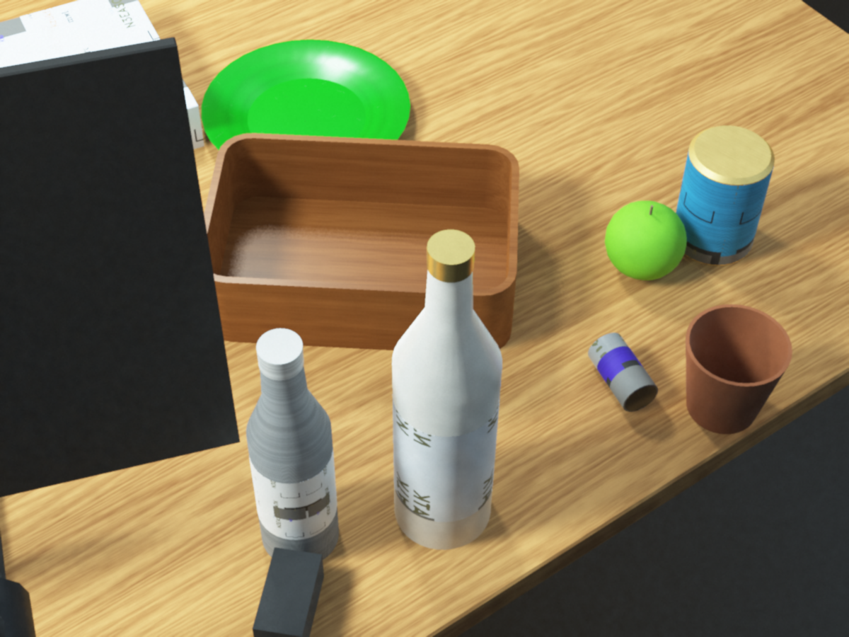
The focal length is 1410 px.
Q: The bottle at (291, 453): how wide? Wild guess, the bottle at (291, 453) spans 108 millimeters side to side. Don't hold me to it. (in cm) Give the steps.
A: Distance from the camera ~ 98.2 cm
Edge pixels: (248, 448), (332, 441)
Size in pixels = sqrt((332 - 248)**2 + (448 - 441)**2) = 84 px
Actual size = distance from the camera * size in pixels / focal length = 98.2 * 84 / 1410 = 5.9 cm
